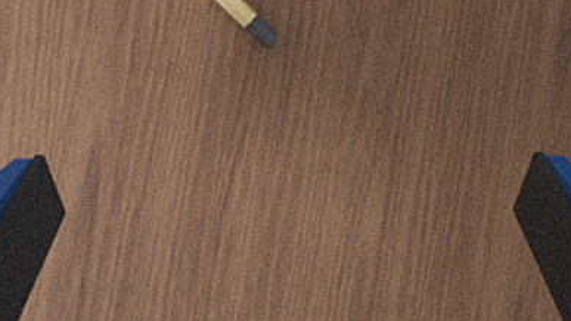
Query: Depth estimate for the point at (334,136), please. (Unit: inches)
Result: 9.1
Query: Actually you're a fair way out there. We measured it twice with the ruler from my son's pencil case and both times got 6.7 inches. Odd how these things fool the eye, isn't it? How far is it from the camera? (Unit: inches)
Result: 6.7
